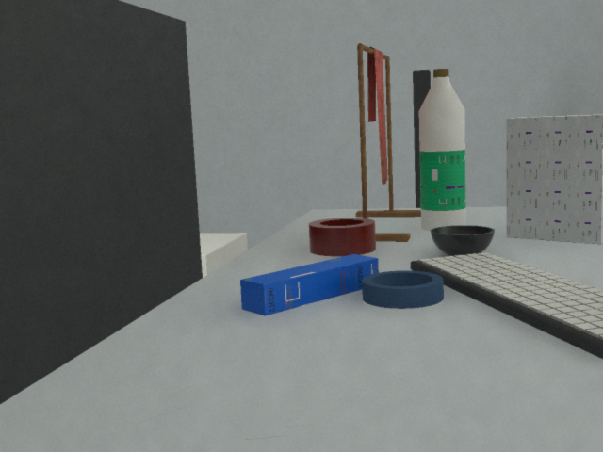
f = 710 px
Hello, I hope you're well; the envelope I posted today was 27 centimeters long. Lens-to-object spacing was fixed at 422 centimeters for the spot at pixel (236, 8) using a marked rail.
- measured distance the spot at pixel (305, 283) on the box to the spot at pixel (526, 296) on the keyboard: 24 centimeters
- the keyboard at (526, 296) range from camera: 75 centimeters
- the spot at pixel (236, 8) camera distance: 422 centimeters
